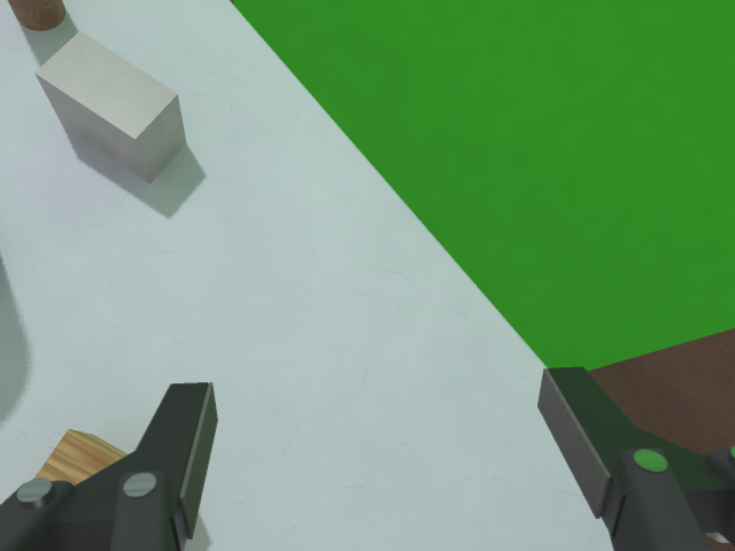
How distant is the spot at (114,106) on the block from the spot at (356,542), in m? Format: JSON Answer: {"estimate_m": 0.243}
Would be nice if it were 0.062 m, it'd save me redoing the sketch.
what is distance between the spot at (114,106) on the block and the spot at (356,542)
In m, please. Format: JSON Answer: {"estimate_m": 0.243}
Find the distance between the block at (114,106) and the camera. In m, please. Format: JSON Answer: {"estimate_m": 0.281}
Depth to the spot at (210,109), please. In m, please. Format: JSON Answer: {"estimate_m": 0.344}
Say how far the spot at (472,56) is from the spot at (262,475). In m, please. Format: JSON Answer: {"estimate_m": 0.519}
